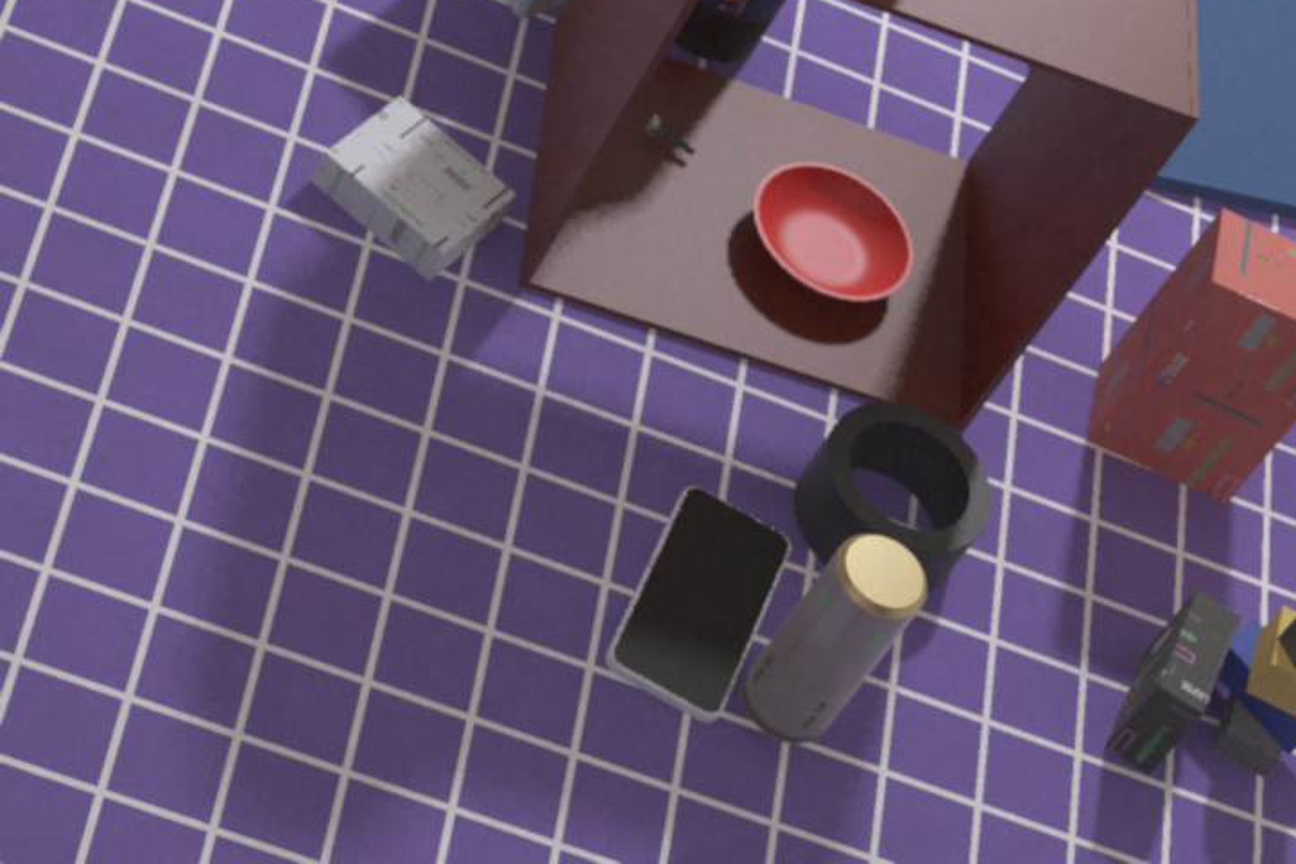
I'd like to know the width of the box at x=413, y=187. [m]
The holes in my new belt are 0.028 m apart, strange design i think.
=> 0.1
